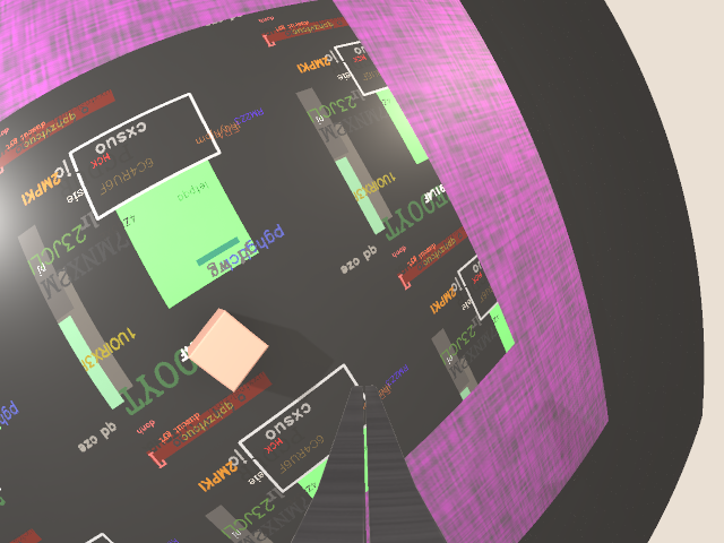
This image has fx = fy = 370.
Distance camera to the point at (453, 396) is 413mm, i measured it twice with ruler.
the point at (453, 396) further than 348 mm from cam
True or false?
True
